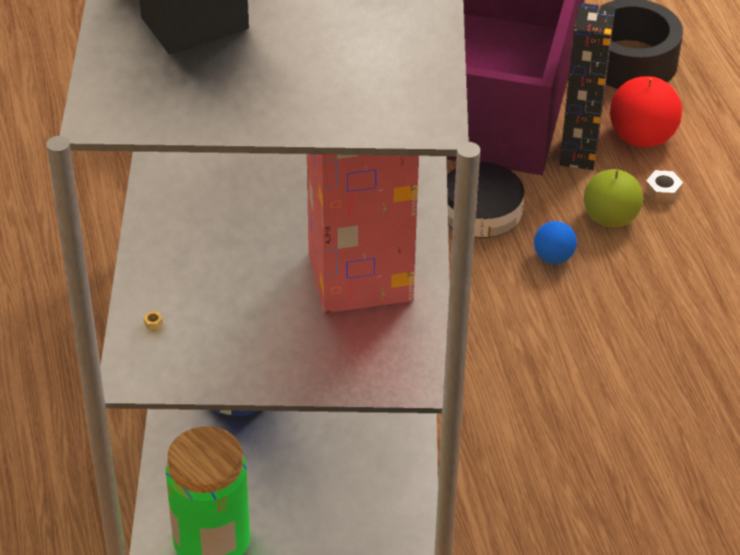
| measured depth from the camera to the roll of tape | 2.14 m |
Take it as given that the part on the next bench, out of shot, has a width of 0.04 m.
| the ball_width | 0.04 m |
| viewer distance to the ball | 1.87 m |
